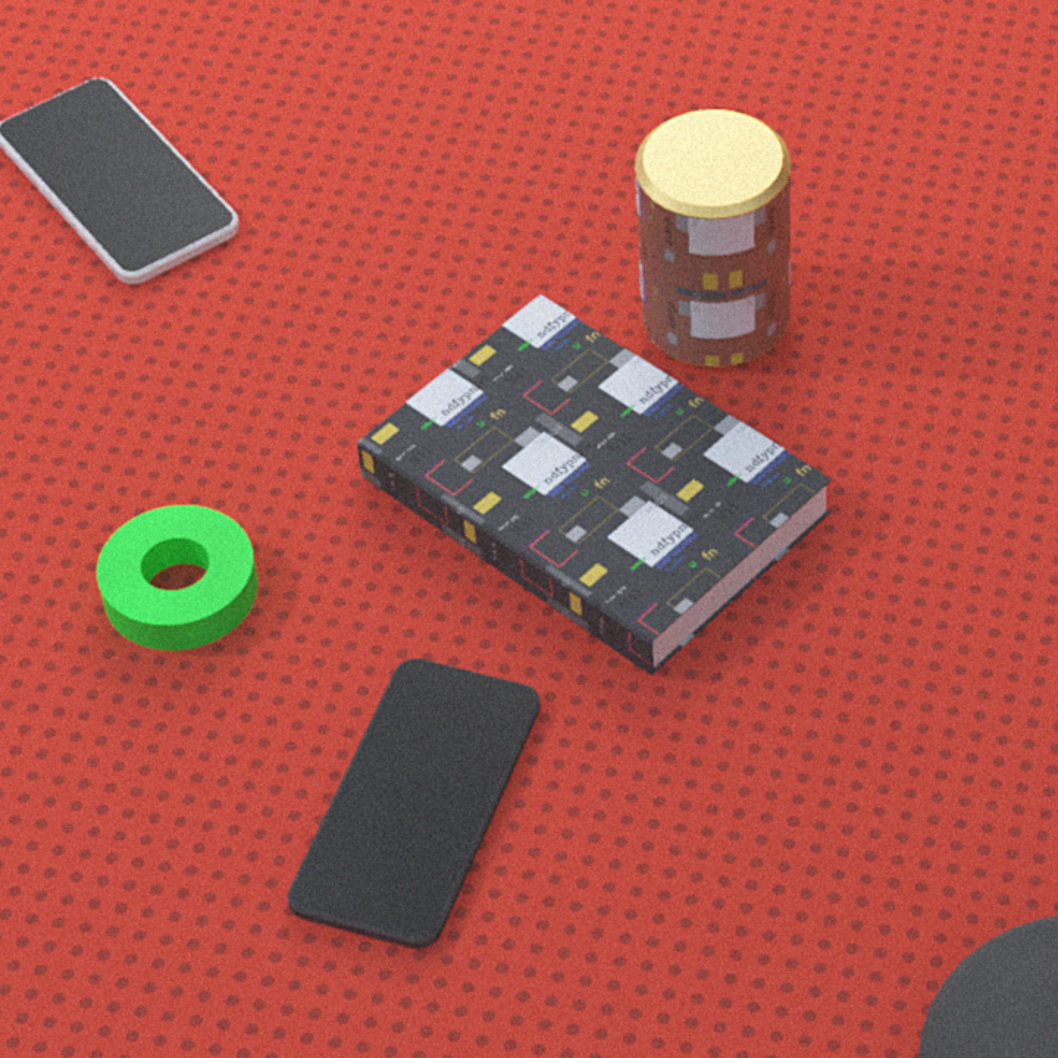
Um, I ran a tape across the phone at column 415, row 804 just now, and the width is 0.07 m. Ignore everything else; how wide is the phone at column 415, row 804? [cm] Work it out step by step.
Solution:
Real span ≈ 7.0 cm (as stated)
So the width is 7.0 cm.
